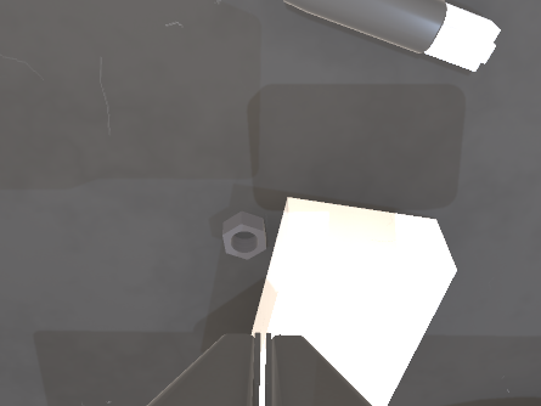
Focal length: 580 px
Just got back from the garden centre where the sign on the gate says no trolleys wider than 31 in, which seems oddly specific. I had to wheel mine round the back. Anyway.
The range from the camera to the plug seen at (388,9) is 5.2 in.
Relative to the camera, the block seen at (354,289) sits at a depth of 6.6 in.
